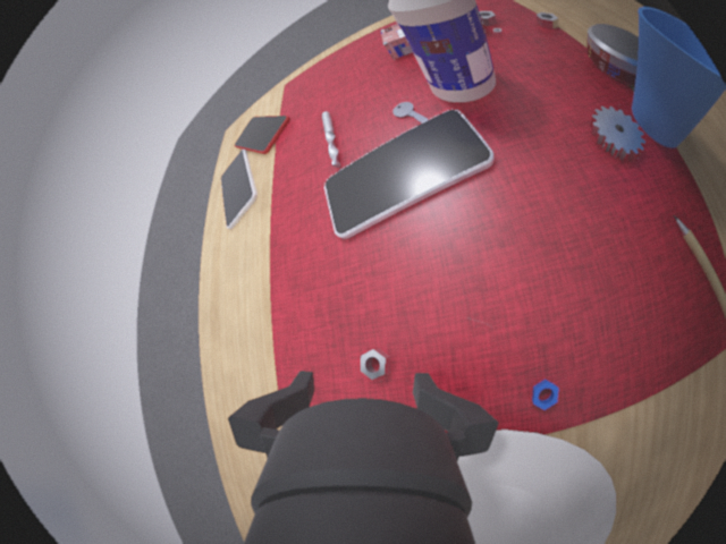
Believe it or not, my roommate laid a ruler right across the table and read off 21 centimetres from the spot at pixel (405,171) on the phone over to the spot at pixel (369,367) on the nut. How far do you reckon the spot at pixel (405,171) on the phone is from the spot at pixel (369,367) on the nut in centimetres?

21 centimetres

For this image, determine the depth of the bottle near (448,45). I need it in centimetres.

about 17.6 centimetres

